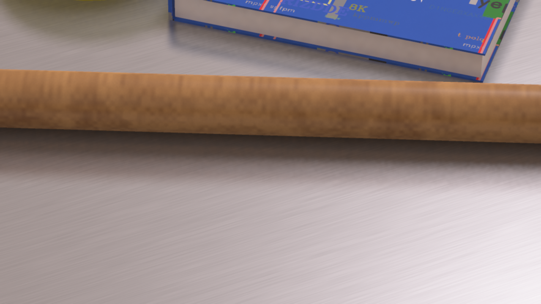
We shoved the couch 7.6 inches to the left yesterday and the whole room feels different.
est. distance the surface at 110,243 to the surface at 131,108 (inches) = 2.7
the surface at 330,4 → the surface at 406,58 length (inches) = 1.7
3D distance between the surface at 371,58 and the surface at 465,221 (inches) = 4.6
